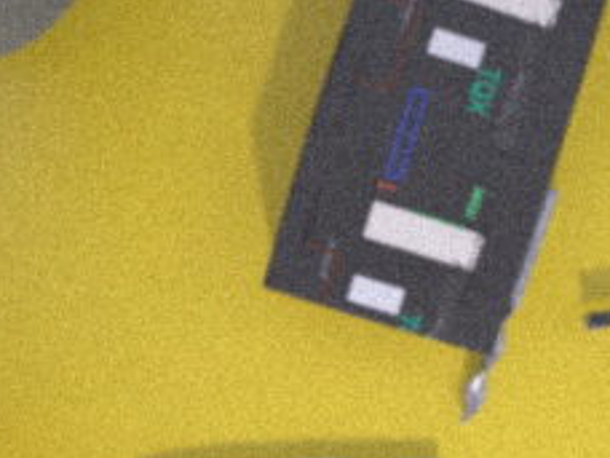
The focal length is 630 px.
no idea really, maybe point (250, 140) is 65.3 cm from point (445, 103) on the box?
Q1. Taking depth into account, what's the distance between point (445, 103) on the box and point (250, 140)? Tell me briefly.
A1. Around 6.3 cm, point to point.

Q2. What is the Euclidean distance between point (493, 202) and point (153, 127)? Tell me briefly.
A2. Close to 10.7 cm.

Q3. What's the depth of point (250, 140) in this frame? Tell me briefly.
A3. Depth: 19.3 cm.

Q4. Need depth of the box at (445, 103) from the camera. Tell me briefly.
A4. About 16 cm.

